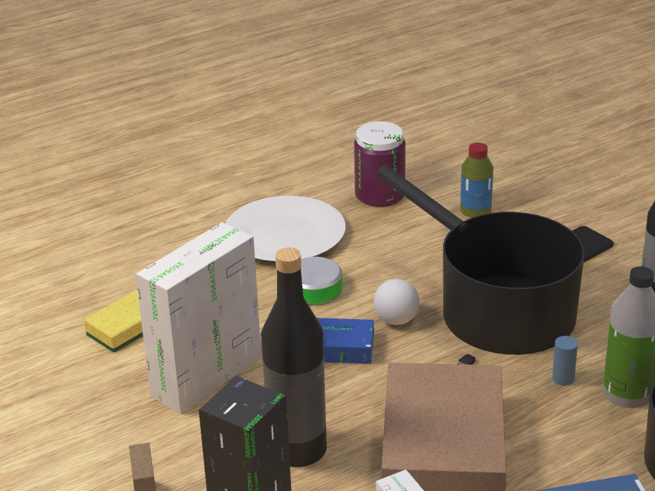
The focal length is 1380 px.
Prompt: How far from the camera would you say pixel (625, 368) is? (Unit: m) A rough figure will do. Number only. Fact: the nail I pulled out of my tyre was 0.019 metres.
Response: 1.8

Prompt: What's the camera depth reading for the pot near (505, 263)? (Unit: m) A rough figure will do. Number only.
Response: 2.1

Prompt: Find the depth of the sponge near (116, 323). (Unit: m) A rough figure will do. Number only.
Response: 2

